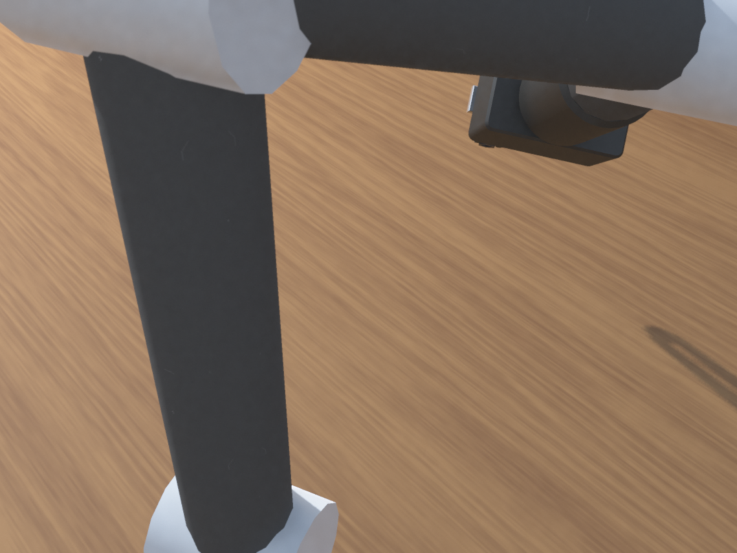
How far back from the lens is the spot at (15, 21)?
21 centimetres
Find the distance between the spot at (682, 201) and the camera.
81.5 centimetres
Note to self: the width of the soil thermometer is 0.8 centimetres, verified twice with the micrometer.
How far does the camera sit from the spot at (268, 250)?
26.9 centimetres
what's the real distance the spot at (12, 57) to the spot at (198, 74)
94.9 centimetres
